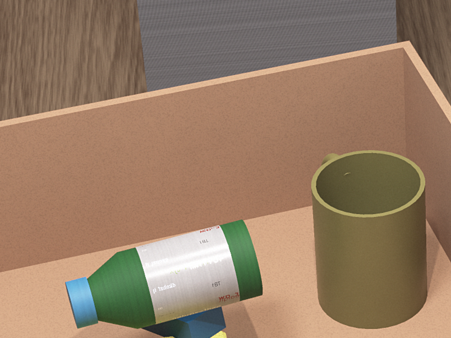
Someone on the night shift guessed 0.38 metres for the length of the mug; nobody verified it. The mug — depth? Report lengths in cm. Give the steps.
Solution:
True size ≈ 11.7 cm
Edges: (367, 150), (372, 328)
Apparent size = sqrt((372 - 367)^2 + (328 - 150)^2) = 178 px
Focal length ≈ 2100 px
Depth = focal length * true size / apparent size = 2100 * 11.7 / 178 = 138.0 cm
